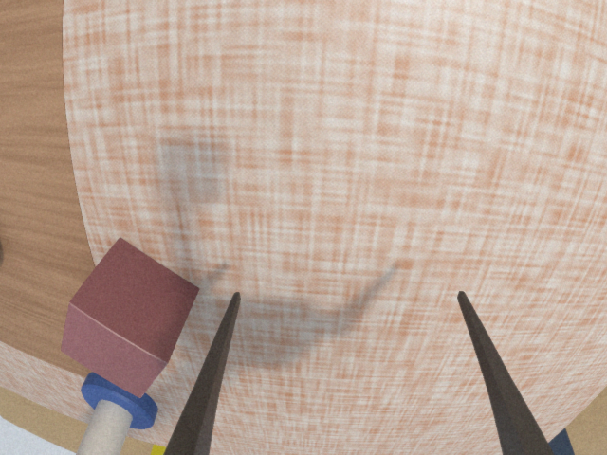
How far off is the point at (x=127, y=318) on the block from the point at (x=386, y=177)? ~6.2in
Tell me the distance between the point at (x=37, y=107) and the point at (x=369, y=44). ~7.5in
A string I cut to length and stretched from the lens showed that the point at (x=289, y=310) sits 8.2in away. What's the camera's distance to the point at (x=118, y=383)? ~7in
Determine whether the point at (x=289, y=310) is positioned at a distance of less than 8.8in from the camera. yep
